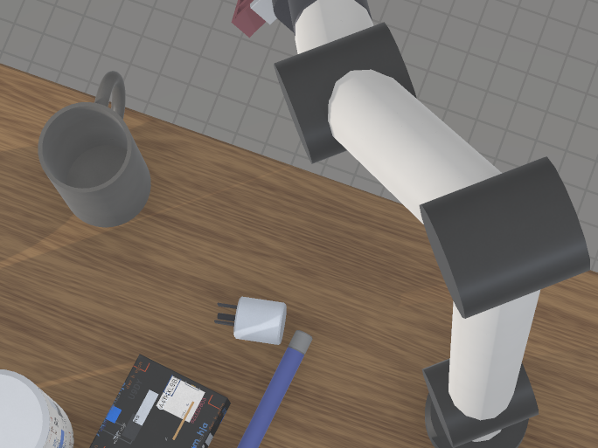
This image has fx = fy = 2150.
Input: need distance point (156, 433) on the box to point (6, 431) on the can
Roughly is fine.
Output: 0.12 m
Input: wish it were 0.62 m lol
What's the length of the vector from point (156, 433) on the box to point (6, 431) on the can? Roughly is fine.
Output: 0.12 m
